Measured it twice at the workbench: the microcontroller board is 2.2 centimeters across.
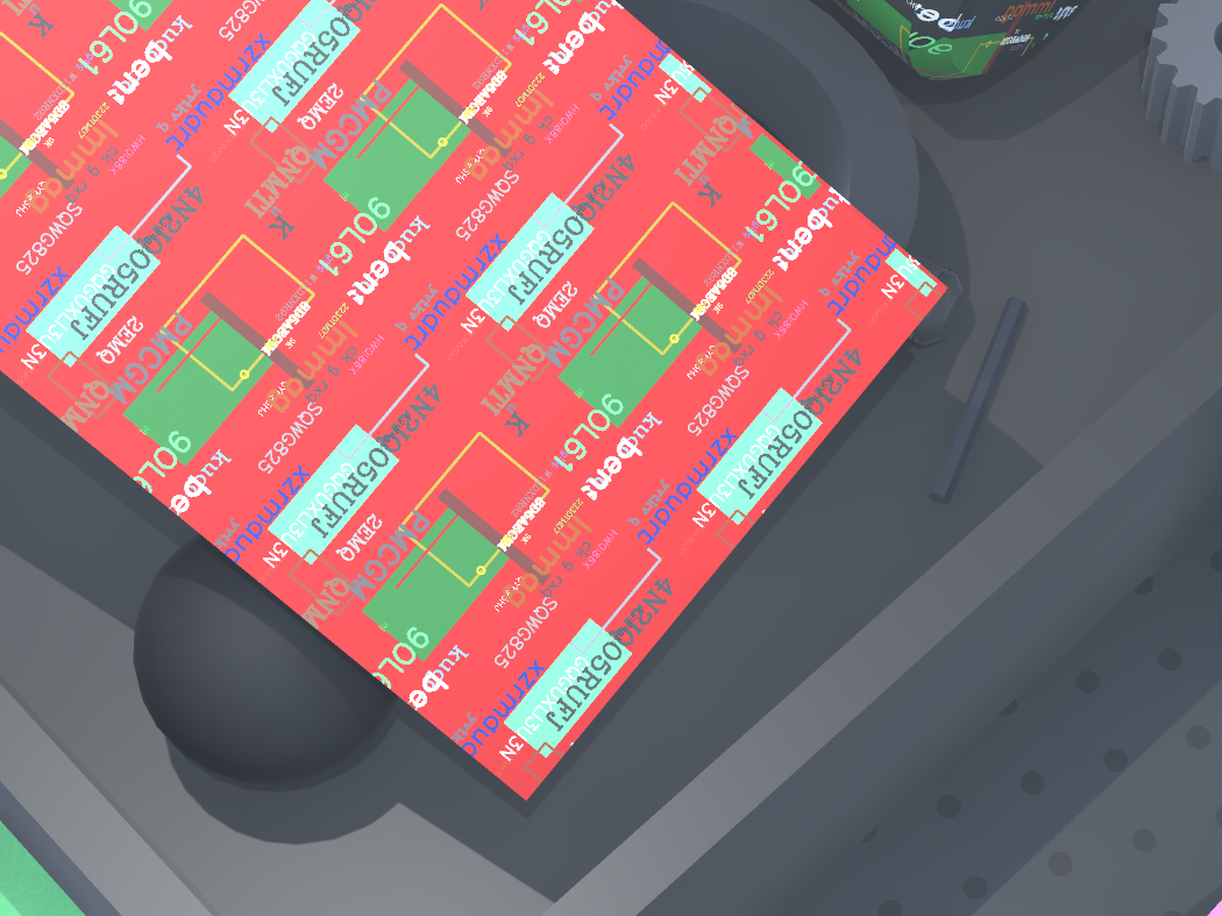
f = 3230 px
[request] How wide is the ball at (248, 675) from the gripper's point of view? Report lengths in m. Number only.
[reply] 0.048
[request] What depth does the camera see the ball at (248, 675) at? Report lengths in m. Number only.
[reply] 0.598
